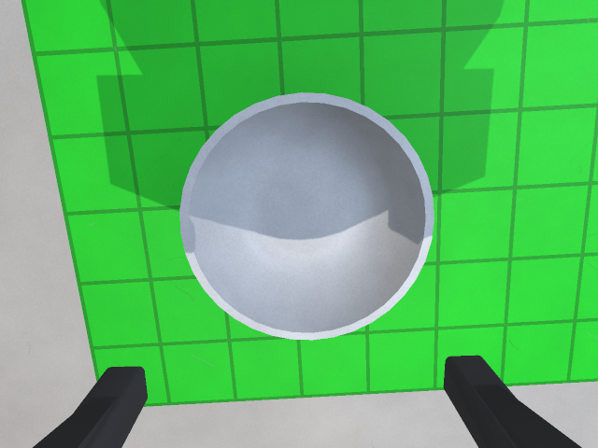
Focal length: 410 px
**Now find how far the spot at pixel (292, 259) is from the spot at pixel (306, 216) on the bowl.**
2 centimetres

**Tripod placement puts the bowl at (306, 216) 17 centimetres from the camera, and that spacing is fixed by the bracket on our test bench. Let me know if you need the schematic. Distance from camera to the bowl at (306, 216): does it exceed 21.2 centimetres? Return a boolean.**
false

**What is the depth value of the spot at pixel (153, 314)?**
18.4 centimetres

